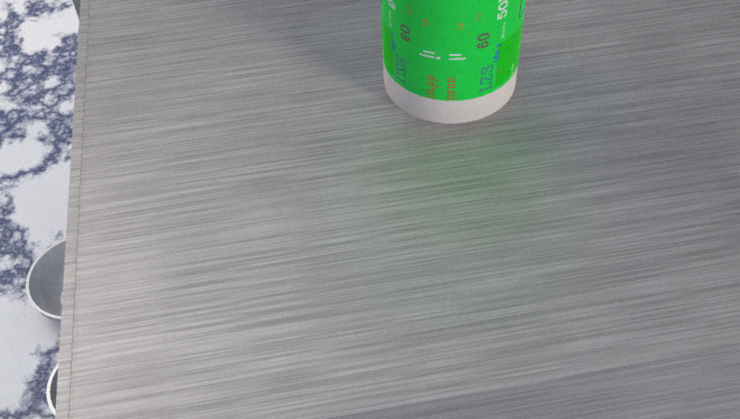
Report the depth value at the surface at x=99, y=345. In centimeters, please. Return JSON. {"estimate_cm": 36.4}
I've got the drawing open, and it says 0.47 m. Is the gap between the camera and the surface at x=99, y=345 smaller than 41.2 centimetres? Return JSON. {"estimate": false}
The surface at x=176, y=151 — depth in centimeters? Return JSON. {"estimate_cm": 55.9}
